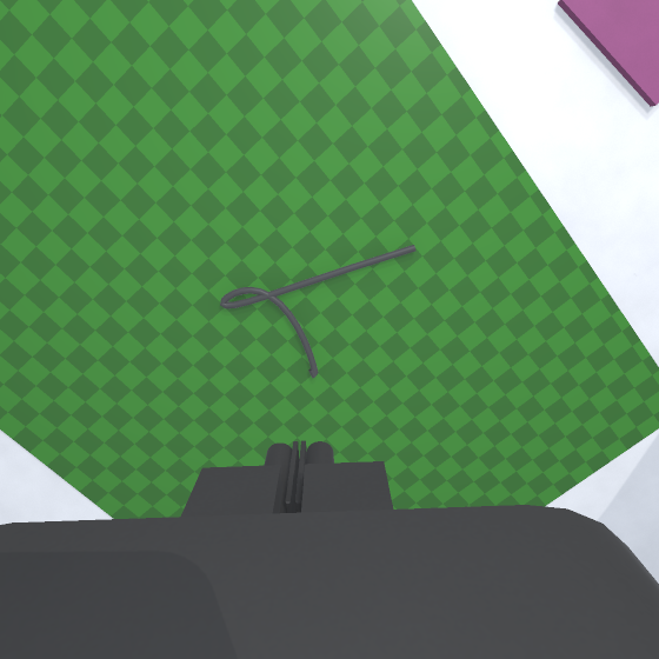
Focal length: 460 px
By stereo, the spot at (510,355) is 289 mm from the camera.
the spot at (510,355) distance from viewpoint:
289 mm
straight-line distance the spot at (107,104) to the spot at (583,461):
365 mm
